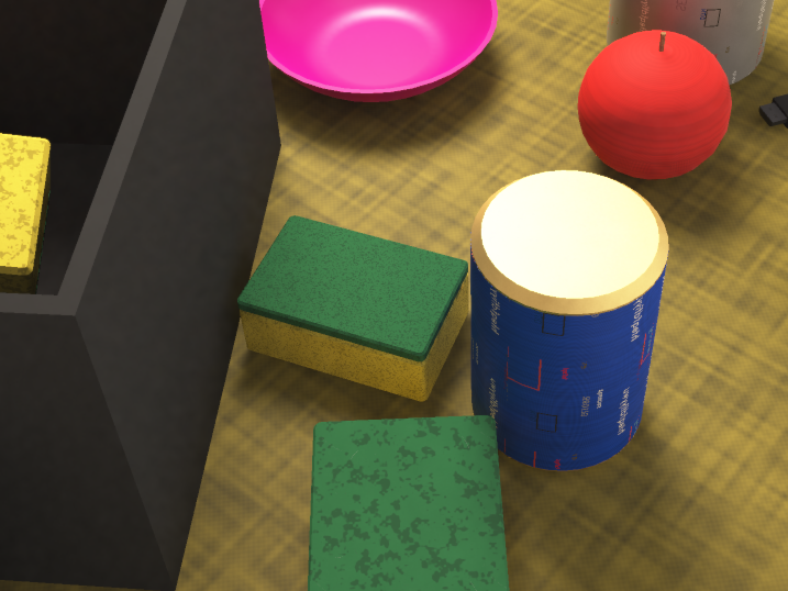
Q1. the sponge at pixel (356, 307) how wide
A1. Looks like 65 mm.

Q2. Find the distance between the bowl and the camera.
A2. 738 mm or so.

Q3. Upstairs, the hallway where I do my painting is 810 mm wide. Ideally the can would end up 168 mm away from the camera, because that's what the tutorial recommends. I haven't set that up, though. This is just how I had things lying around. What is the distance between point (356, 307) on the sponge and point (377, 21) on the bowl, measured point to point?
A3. roughly 247 mm

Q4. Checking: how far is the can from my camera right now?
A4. Roughly 449 mm from the viewpoint.

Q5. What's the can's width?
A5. The can: about 71 mm.

